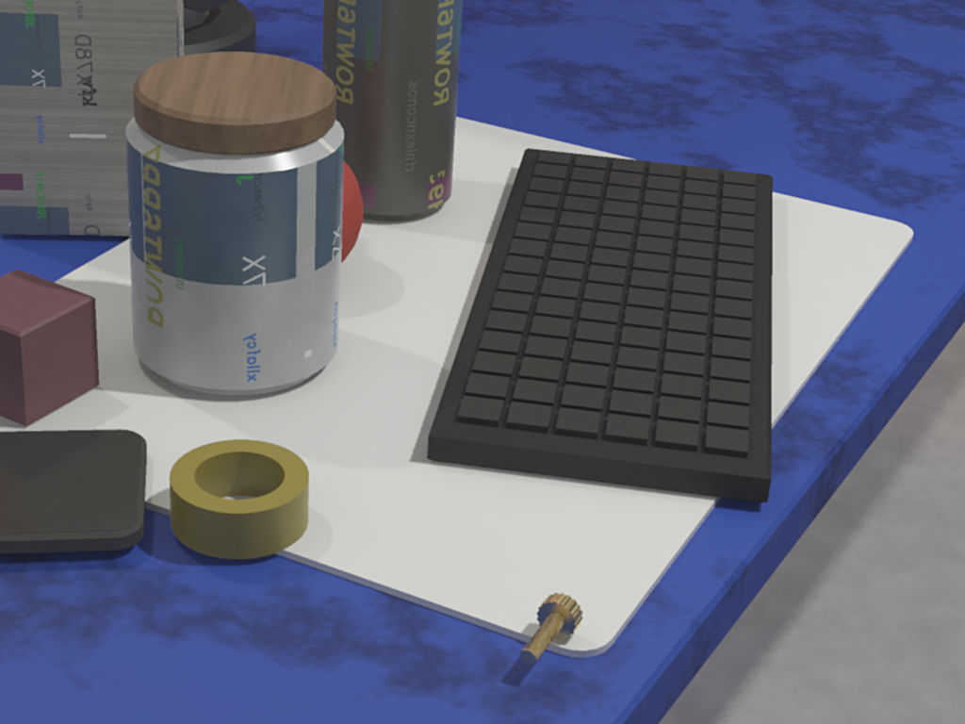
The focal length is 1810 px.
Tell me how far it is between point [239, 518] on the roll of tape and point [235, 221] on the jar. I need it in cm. 12.6
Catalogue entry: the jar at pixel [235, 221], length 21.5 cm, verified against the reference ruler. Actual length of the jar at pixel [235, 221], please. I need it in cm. 21.5
